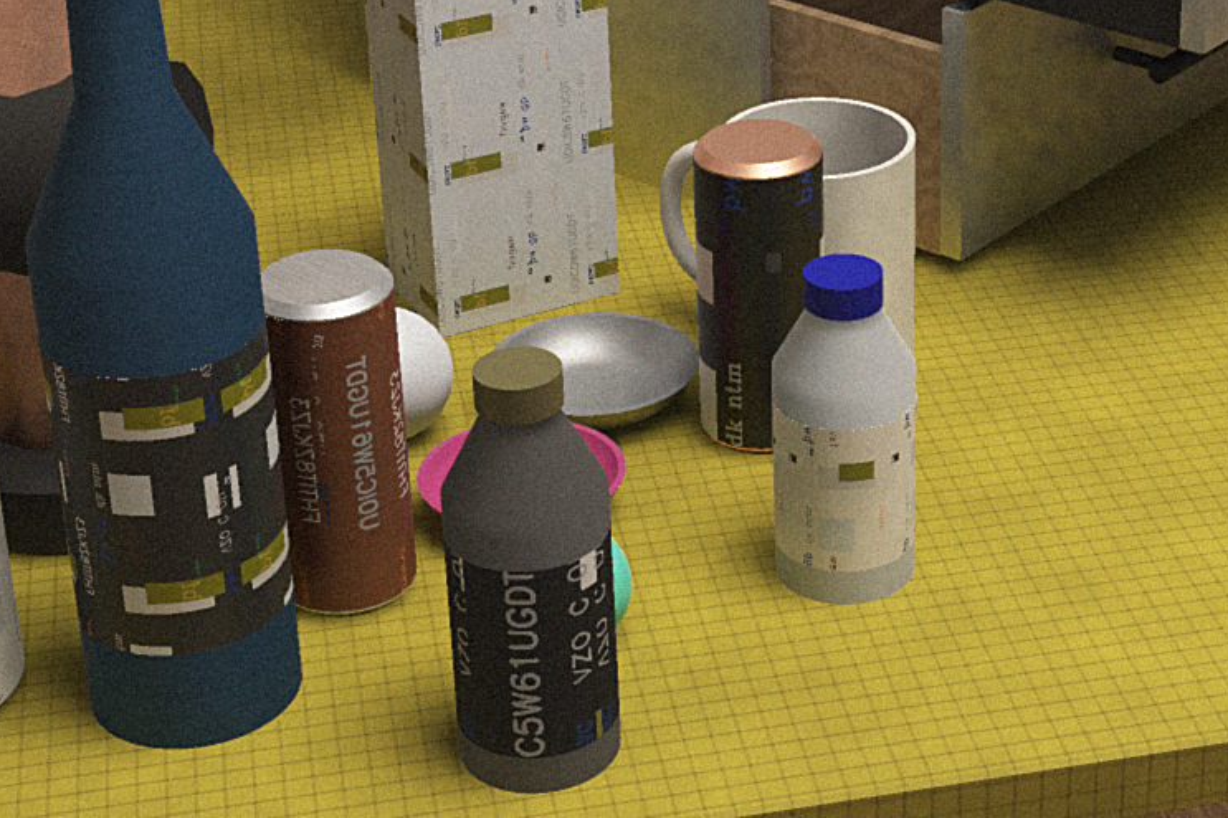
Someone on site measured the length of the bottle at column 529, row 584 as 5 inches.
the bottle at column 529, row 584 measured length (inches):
5
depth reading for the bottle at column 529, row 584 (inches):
29
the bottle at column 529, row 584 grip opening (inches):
2
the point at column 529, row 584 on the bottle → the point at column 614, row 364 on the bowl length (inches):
10
